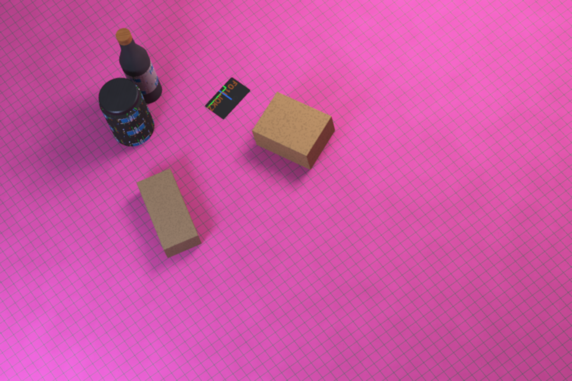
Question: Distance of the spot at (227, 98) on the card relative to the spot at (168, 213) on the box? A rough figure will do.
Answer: 0.3 metres

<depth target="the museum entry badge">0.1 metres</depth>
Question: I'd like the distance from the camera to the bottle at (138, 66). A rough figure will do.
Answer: 3.5 metres

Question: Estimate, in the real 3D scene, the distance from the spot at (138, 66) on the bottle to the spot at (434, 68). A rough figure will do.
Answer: 0.6 metres

